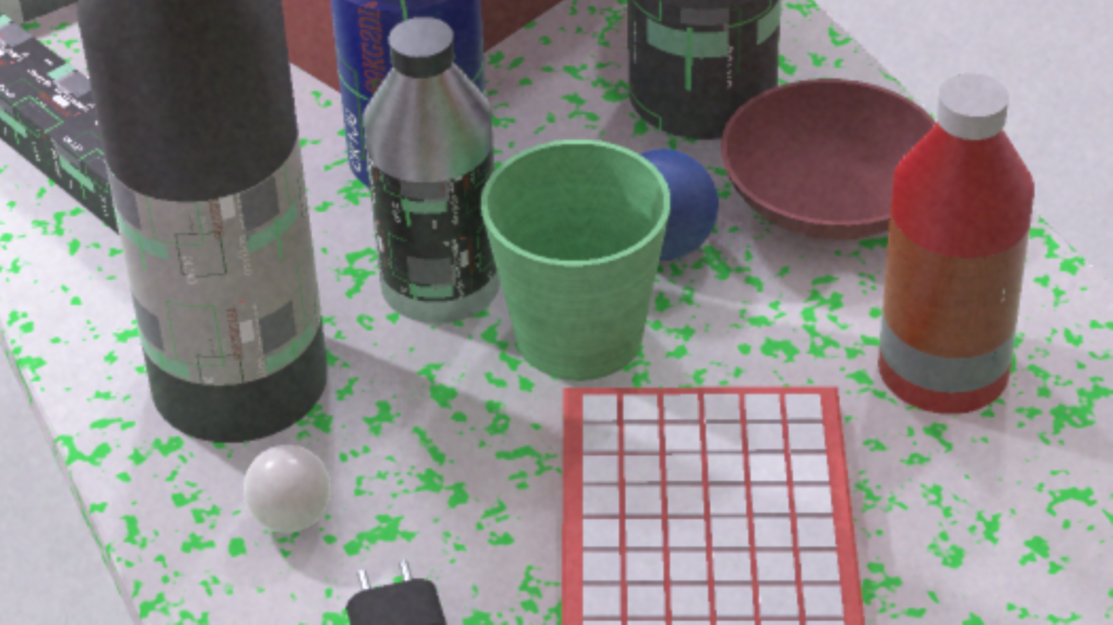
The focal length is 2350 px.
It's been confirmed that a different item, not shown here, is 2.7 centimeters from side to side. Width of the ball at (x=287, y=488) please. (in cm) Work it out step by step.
Depth: about 106.4 cm
Edges: (244, 488), (329, 488)
Span in pixels = 329 - 244 = 85 px
Actual span = depth * span in pixels / focal length = 106.4 * 85 / 2350 = 3.8 cm
